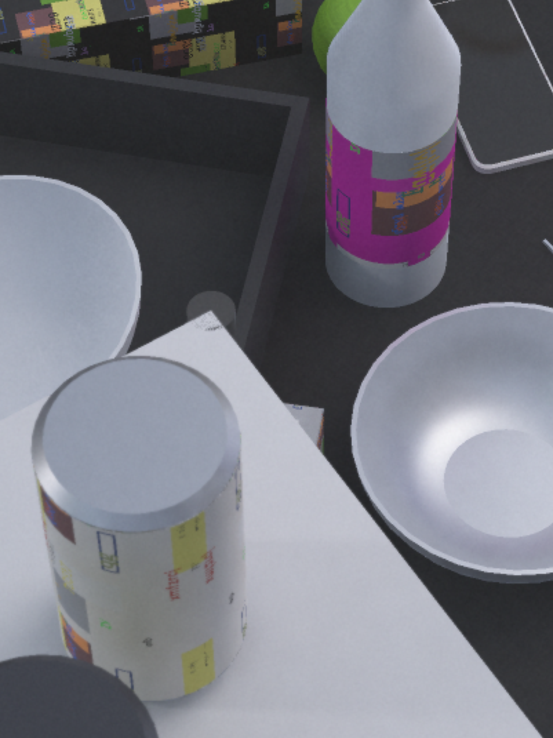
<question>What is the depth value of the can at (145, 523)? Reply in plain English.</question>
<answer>The camera sees the can at (145, 523) at a depth of 77.3 cm.</answer>
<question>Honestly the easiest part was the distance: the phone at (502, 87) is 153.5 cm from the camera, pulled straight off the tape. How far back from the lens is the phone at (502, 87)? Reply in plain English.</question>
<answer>The range from the camera to the phone at (502, 87) is 153.5 cm.</answer>
